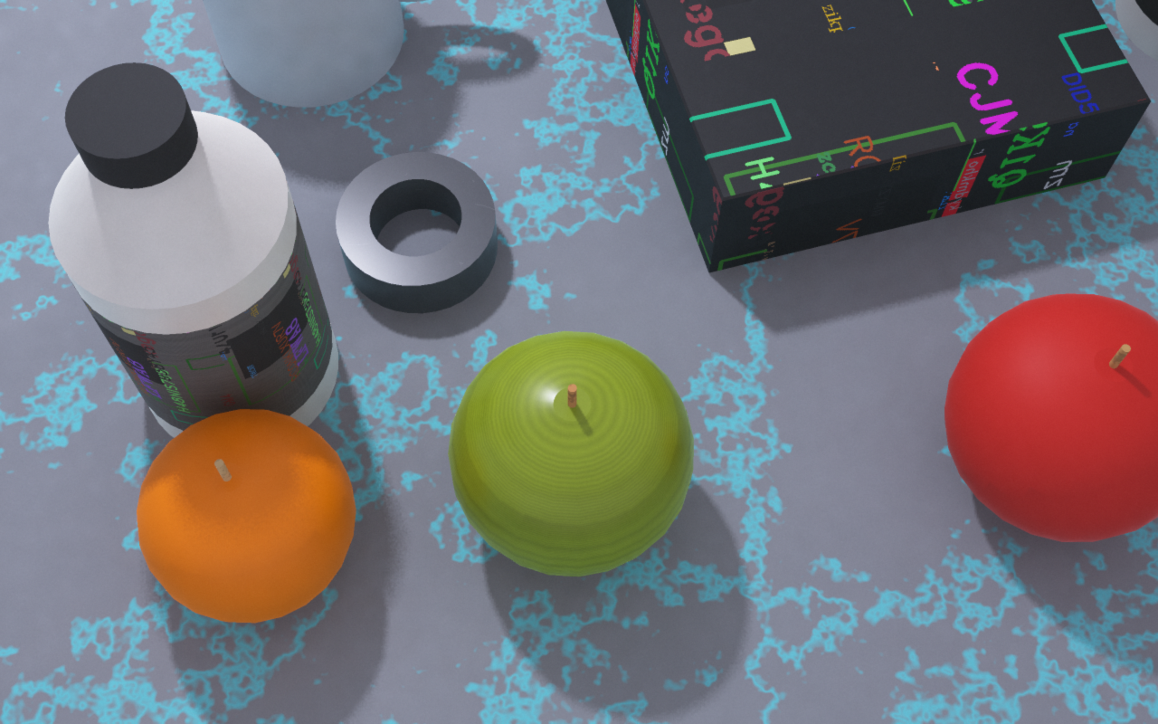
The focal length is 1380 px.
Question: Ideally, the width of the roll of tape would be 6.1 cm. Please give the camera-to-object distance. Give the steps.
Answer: Physical span: about 5.4 cm
Endpoints: (339, 243), (495, 221)
Span in the image = sqrt((495 - 339)^2 + (243 - 221)^2) = 158 px
Distance from the camera = focal length * physical span / span in the image = 1380 * 5.4 / 158 = 47.2 cm
